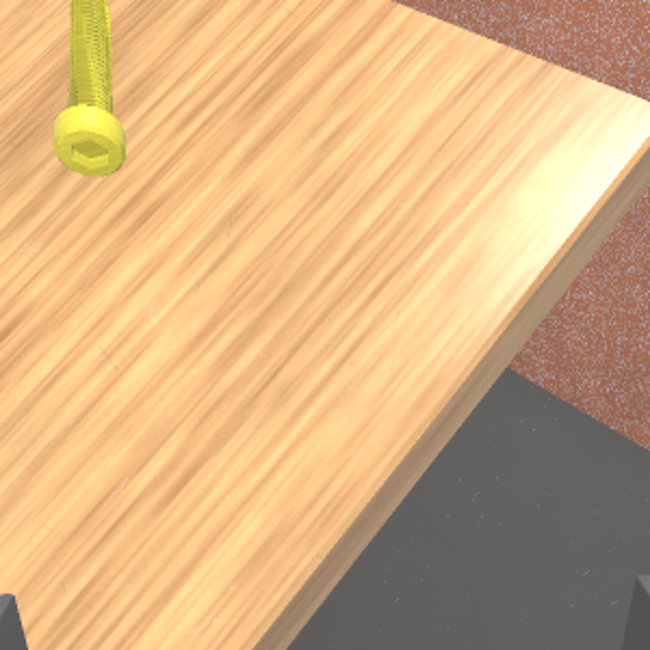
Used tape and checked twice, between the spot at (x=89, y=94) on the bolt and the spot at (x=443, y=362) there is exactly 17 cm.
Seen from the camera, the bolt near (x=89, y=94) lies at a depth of 29 cm.
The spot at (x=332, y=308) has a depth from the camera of 23 cm.
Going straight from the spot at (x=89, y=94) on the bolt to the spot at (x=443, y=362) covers 17 cm.
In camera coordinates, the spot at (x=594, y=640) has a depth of 93 cm.
